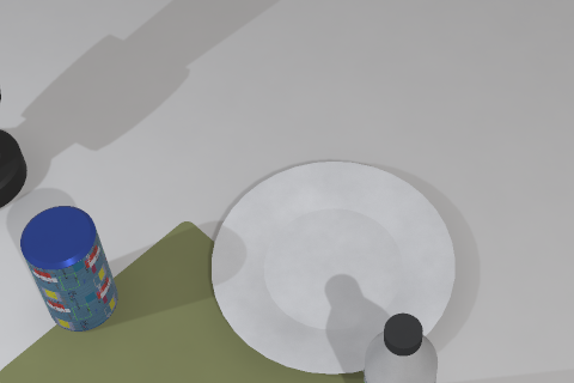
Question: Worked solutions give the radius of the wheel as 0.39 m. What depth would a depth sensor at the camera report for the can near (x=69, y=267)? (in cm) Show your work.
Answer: Real size ≈ 6.2 cm
Edges: (36, 282), (104, 255)
Size in pixels = sqrt((104 - 36)^2 + (282 - 255)^2) = 73 px
Focal length ≈ 1070 px
Distance = focal length * real size / size in pixels = 1070 * 6.2 / 73 = 90.9 cm
